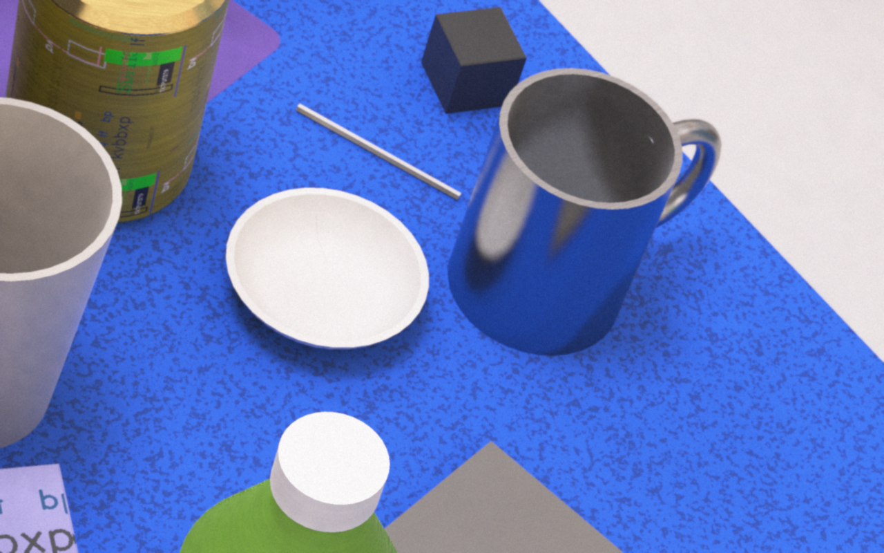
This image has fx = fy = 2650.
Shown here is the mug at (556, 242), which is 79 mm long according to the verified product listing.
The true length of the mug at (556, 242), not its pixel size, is 79 mm.
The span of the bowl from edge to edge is 56 mm.
